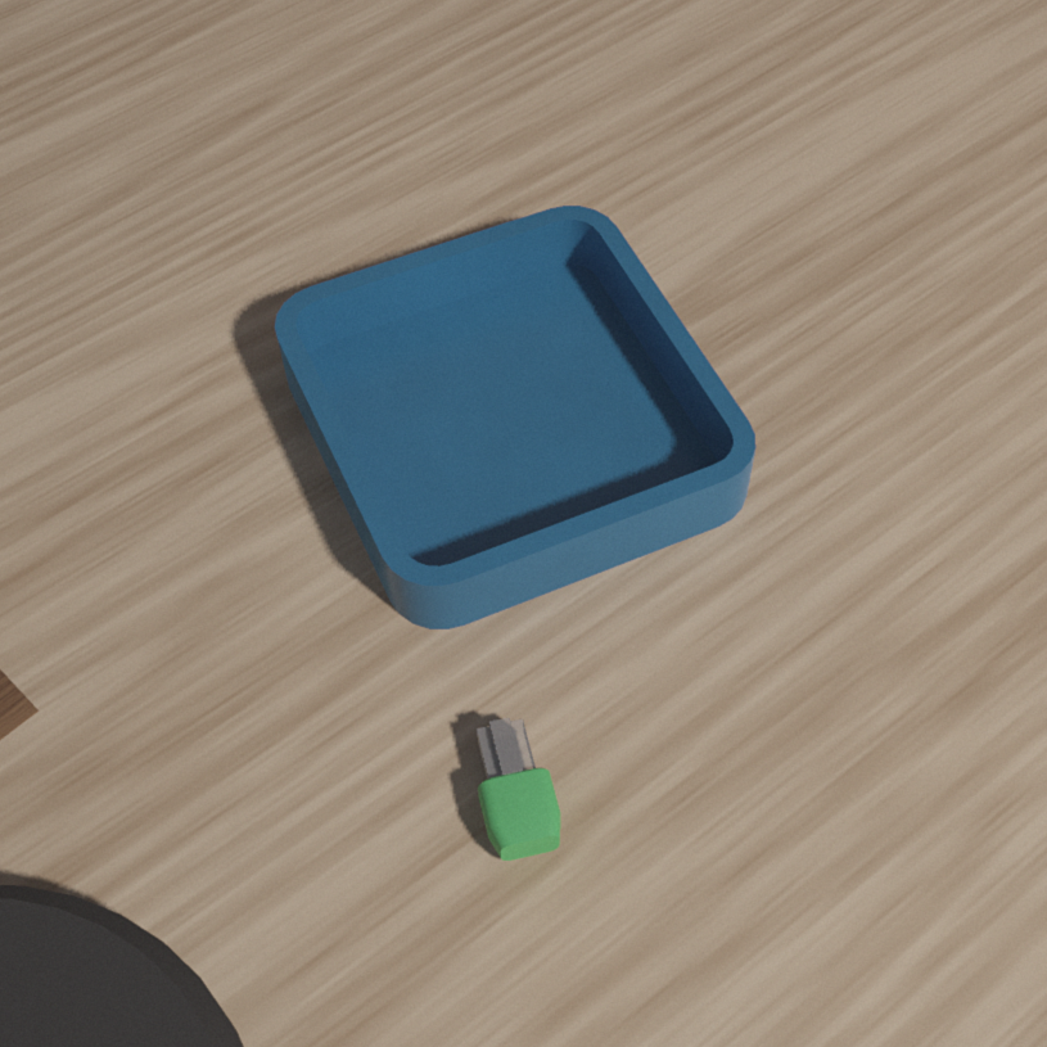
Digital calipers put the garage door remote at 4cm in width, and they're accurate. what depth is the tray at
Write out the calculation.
True span: about 10.7 cm
Endpoints: (332, 477), (691, 338)
Span in pixels = sqrt((691 - 332)^2 + (477 - 338)^2) = 385 px
Focal length: about 1460 px
Distance = focal length * true span / span in pixels = 1460 * 10.7 / 385 = 40.6 cm
